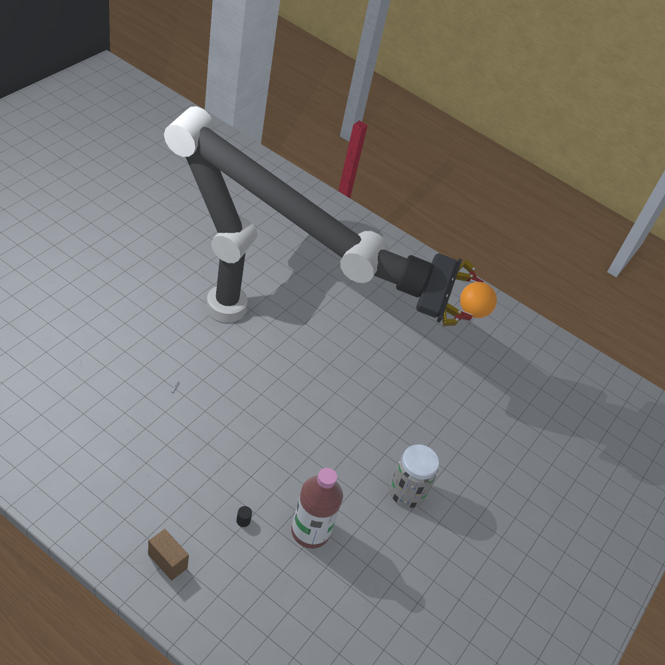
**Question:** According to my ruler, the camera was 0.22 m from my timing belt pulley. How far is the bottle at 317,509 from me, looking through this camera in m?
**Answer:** 1.4 m

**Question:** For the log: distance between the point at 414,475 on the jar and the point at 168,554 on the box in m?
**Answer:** 0.43 m

